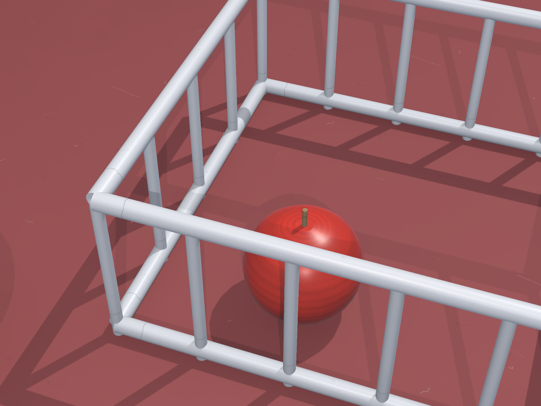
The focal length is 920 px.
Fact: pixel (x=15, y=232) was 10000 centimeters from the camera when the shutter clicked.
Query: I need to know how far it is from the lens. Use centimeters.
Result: About 51.6 centimeters, going by the photo. Is 10000 centimeters a typo?
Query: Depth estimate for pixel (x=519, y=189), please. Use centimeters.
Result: 54.1 centimeters
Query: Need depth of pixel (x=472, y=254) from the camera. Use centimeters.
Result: 50.4 centimeters
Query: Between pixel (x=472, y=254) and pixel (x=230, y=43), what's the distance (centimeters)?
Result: 17.8 centimeters
